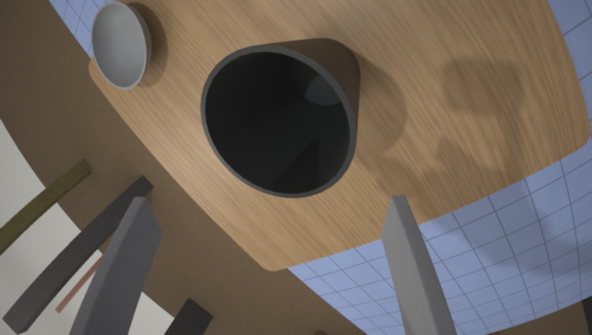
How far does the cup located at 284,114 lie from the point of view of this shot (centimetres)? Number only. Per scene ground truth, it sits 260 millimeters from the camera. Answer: 26
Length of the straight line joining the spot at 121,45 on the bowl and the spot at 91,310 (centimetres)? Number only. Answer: 38.5
